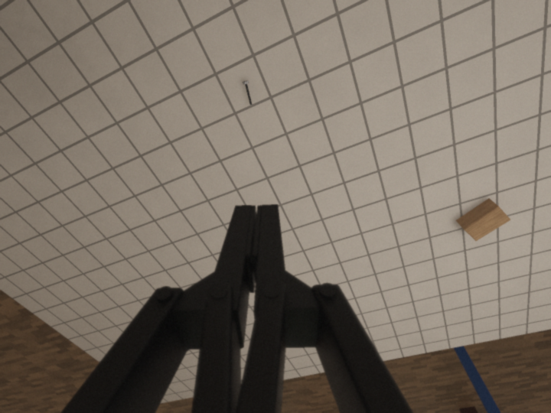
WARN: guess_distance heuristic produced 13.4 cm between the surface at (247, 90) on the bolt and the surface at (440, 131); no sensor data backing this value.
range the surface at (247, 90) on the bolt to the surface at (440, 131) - 24.3 cm
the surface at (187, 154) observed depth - 37.9 cm
